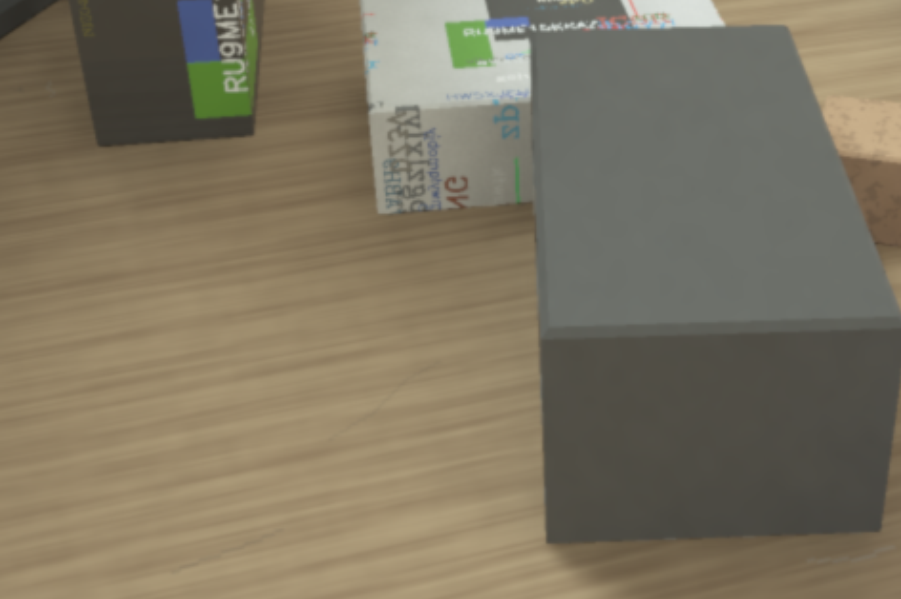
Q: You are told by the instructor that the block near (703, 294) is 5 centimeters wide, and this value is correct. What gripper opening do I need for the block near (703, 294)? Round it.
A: 5 centimeters
